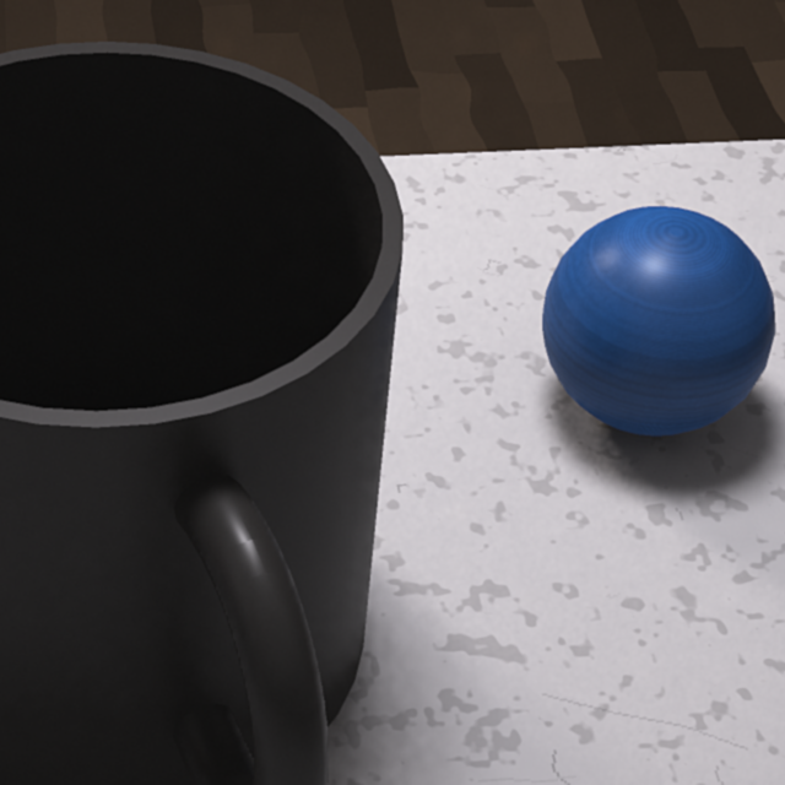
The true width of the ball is 0.04 metres.
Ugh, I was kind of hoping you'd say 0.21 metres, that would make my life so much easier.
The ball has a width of 0.04 metres.
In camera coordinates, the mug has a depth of 0.29 metres.
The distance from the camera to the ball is 0.38 metres.
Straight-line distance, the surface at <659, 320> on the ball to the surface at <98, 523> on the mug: 0.13 metres.
